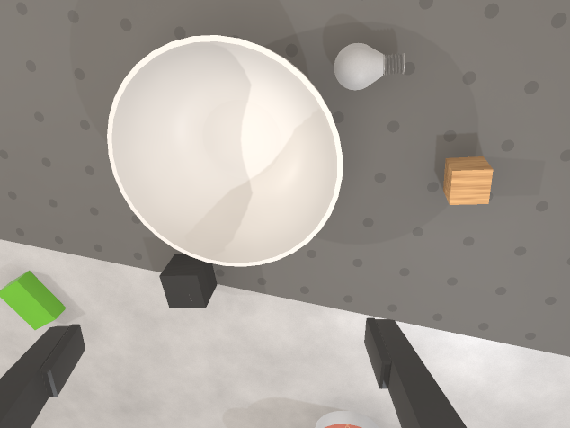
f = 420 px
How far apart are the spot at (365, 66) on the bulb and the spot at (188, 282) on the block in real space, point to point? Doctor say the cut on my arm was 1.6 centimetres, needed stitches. 20.2 centimetres.
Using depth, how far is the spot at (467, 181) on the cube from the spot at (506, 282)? 10.6 centimetres.
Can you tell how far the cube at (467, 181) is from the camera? 26.5 centimetres.
